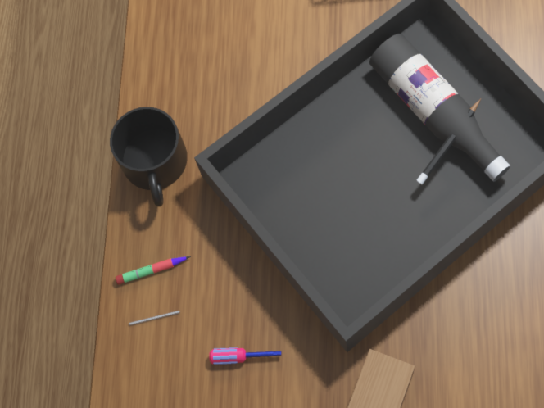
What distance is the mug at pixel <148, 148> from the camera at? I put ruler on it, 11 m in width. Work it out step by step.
11 m can't be right, so I'll go by the picture.
Actual span ≈ 10.7 cm
Edge pixels: (118, 119), (179, 176)
Span in the image = √((179 - 118)² + (176 - 119)²) = 83 px
Focal length ≈ 1190 px
Depth = focal length · actual span / span in the image = 1190 · 10.7 / 83 = 153.4 cm
